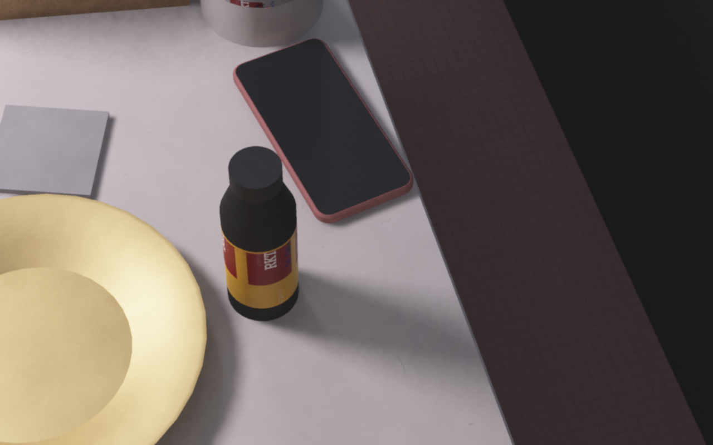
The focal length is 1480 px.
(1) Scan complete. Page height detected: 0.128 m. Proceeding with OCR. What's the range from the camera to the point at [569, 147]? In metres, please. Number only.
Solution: 1.774
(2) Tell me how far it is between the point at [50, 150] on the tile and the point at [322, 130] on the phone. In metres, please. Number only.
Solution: 0.18
